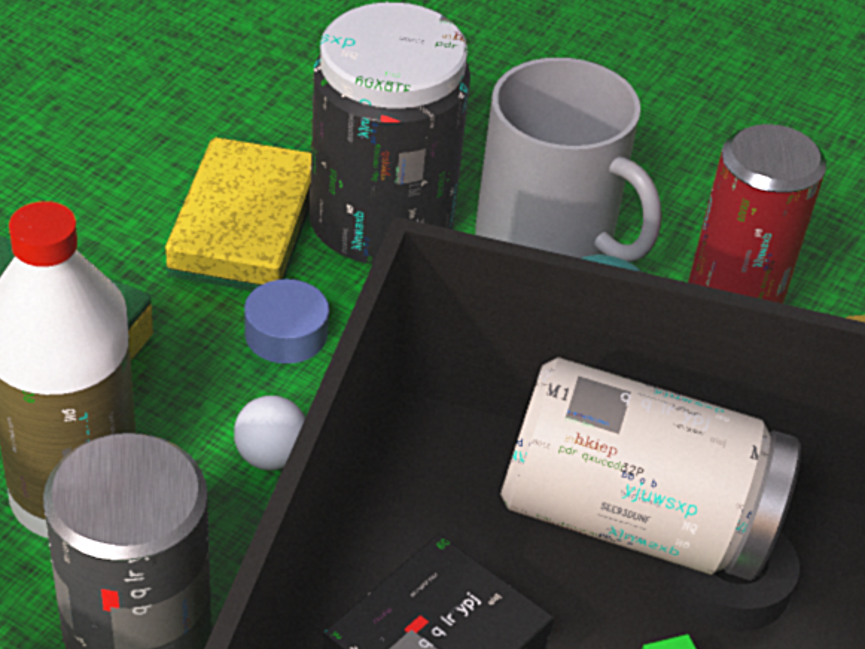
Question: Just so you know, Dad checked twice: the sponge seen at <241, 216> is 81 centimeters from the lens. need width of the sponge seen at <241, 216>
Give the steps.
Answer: Depth = 81.0 cm, as given
Edge pixels: (183, 205), (302, 226)
Size in the image = √((302 - 183)² + (226 - 205)²) = 121 px
Focal length ≈ 1750 px
Physical size = depth × size in the image / focal length = 81.0 × 121 / 1750 = 5.6 cm
